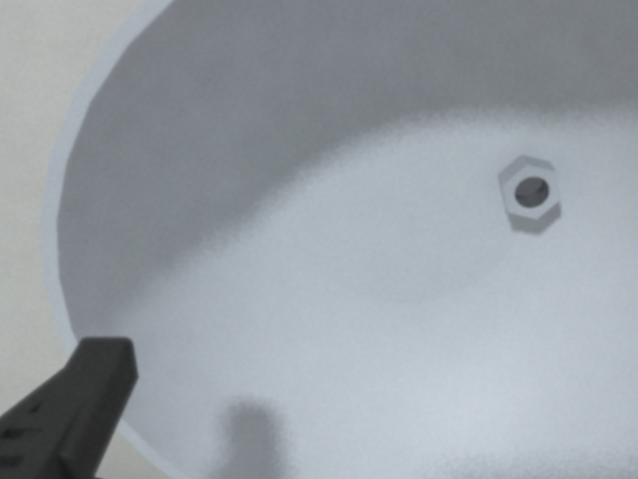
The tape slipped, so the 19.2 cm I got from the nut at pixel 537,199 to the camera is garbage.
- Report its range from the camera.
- 17 cm
